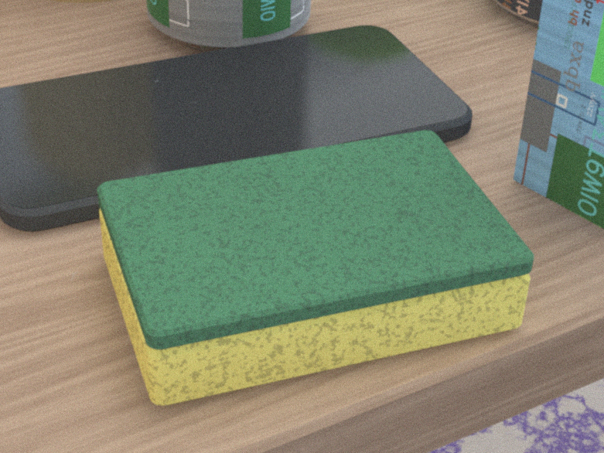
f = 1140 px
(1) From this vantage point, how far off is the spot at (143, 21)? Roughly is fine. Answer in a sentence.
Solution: In camera coordinates, the spot at (143, 21) has a depth of 45 cm.
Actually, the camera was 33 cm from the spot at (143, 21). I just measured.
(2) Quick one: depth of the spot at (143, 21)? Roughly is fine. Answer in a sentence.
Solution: The z-distance from the camera to the spot at (143, 21) is 33 cm.
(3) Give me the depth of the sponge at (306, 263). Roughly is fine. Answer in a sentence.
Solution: Along the camera's viewing axis, the sponge at (306, 263) is 21 cm out.
